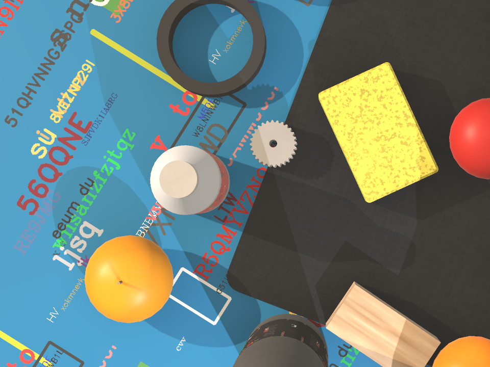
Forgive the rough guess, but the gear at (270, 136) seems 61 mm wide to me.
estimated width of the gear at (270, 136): 38 mm.
